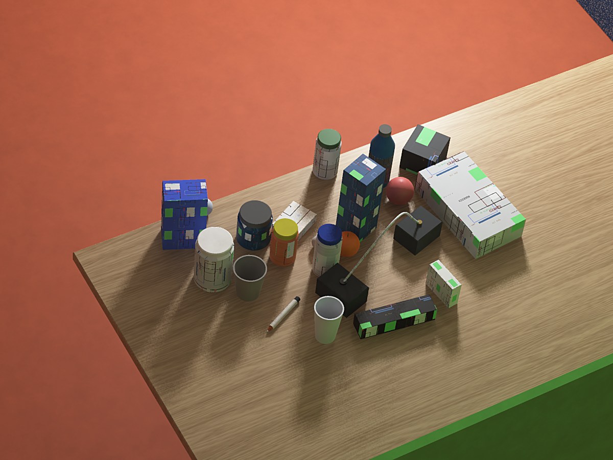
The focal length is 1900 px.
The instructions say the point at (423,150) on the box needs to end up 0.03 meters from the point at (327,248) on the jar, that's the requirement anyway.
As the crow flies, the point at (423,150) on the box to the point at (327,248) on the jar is 0.43 meters.
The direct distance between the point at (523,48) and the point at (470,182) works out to 1.42 meters.
